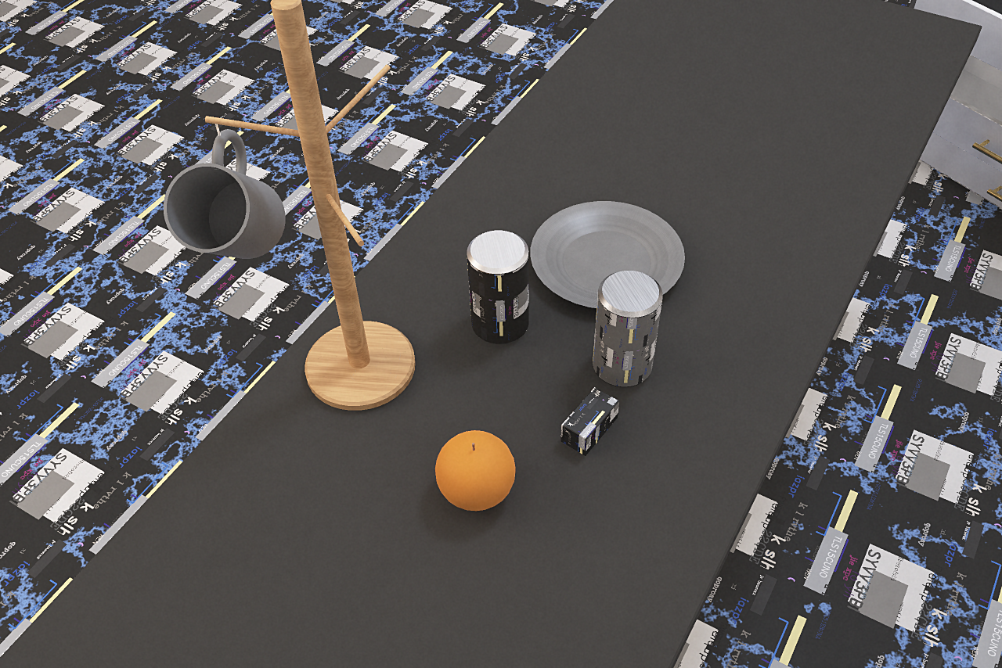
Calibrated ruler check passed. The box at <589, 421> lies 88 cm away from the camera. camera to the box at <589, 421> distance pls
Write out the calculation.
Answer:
Depth = 88.0 cm (from the question)
So the depth is 88.0 cm.
